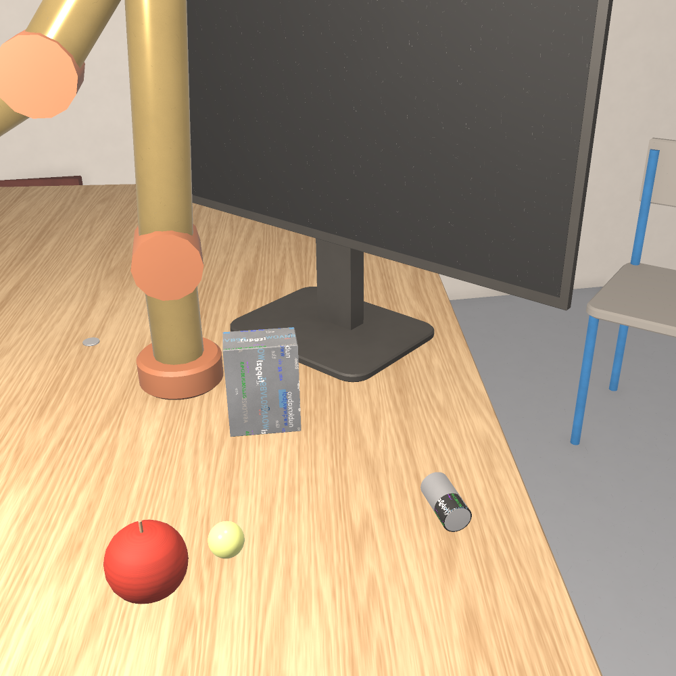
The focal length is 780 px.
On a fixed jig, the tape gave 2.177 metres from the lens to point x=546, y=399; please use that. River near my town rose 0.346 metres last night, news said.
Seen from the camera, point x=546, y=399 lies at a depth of 2.177 metres.
